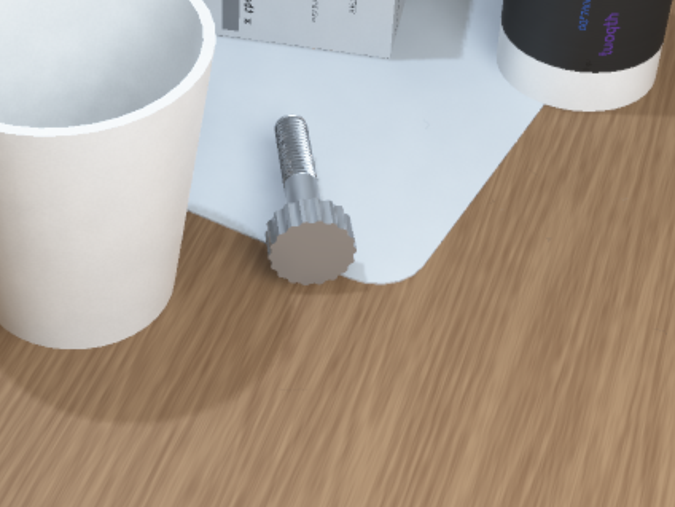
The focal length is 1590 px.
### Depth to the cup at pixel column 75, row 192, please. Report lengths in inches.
14.7 inches

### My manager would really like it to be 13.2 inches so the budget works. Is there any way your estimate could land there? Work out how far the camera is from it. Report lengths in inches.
14.7 inches

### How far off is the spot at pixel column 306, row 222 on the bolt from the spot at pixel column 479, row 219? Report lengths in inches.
2.5 inches

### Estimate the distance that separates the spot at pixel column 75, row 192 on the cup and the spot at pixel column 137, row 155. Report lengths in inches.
0.7 inches

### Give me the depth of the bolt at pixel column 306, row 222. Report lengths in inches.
16.8 inches

